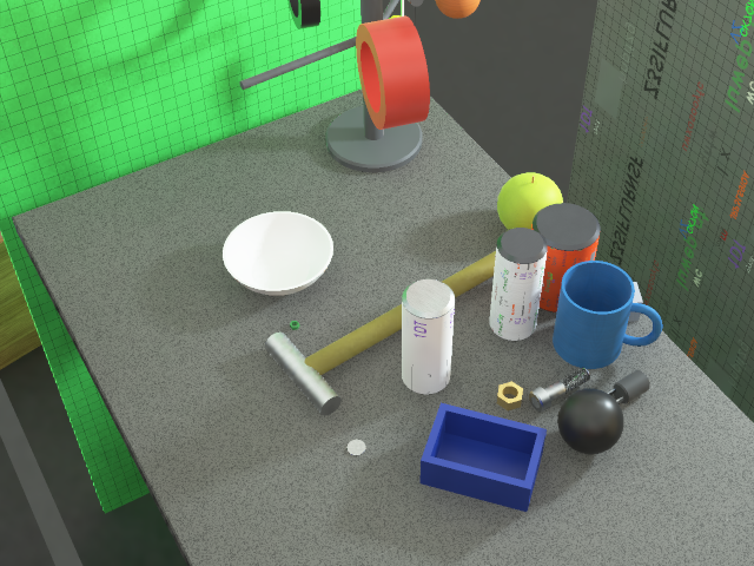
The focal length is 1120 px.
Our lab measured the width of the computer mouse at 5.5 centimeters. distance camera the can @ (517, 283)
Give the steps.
Actual span ~ 5.1 cm
Opposite edges: (493, 280), (541, 287)
Span in pixels = sqrt((541 - 493)**2 + (287 - 280)**2) = 49 px
Distance from the camera = focal length * actual span / span in pixels = 1120 * 5.1 / 49 = 116.6 cm
